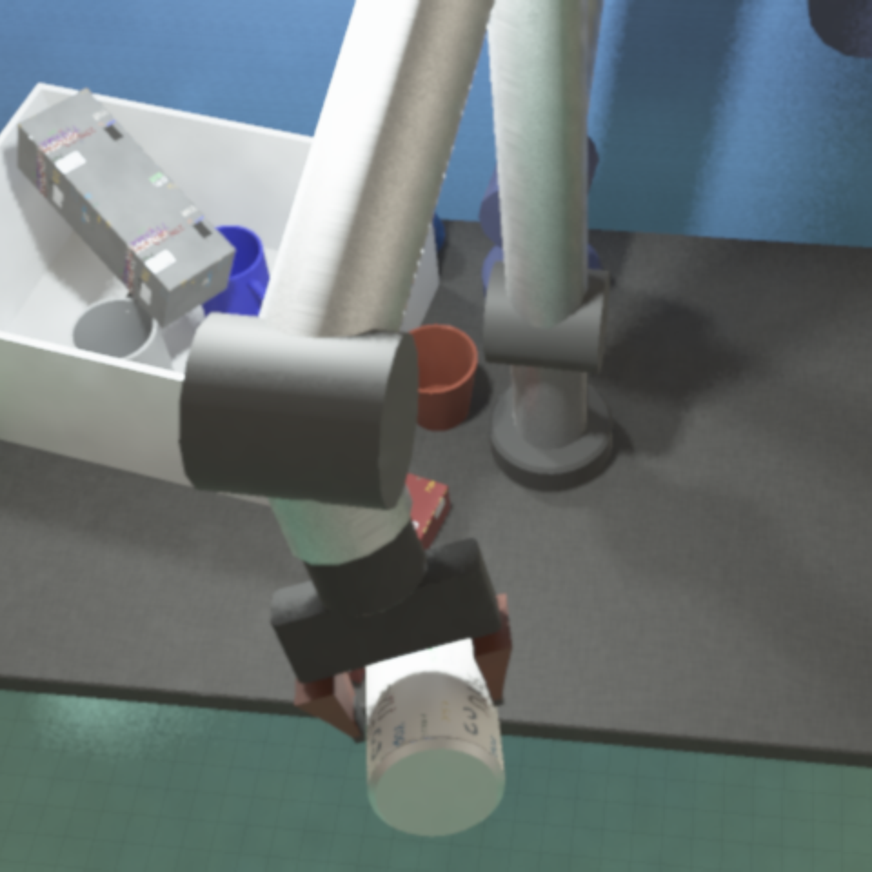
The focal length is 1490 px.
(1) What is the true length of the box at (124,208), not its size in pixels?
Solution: 21.9 centimetres
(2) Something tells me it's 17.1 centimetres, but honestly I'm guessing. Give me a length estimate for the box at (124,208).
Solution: 21.9 centimetres
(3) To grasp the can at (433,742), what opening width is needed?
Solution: 7 centimetres
